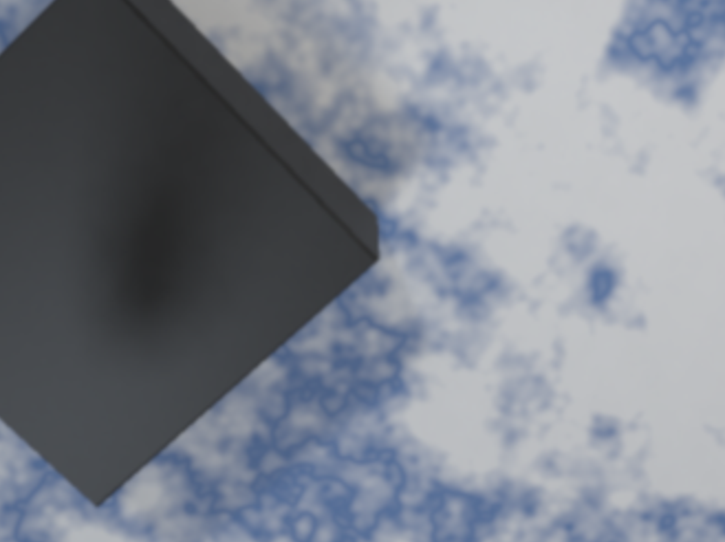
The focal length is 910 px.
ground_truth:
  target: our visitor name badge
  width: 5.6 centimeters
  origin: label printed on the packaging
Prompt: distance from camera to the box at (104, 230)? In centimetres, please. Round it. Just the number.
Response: 16

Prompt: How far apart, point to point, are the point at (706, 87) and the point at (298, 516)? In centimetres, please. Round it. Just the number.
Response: 13

